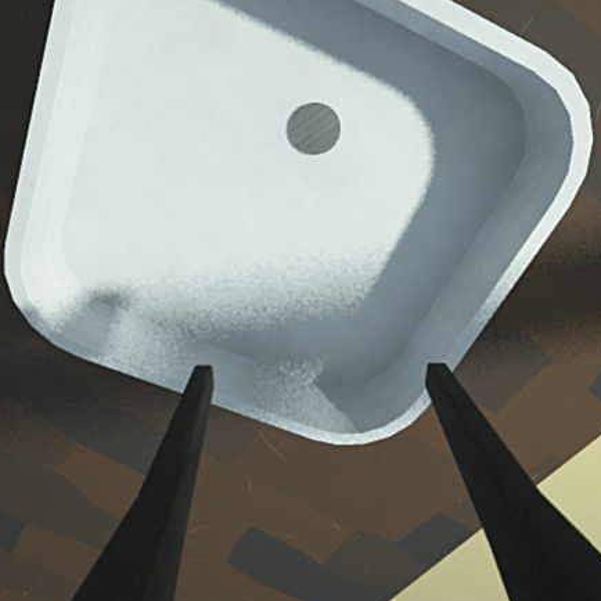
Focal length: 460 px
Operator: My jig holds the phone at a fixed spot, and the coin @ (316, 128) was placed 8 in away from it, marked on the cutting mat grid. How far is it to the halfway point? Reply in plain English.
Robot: That would be 4 in.
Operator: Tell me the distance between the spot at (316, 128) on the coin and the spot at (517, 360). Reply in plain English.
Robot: The direct distance between the spot at (316, 128) on the coin and the spot at (517, 360) works out to 6.8 in.
